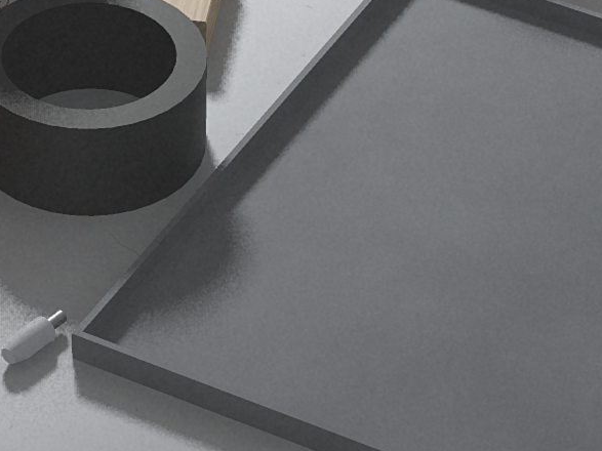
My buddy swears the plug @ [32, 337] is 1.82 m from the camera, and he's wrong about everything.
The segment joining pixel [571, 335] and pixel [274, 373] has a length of 0.13 m.
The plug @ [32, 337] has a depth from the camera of 1.6 m.
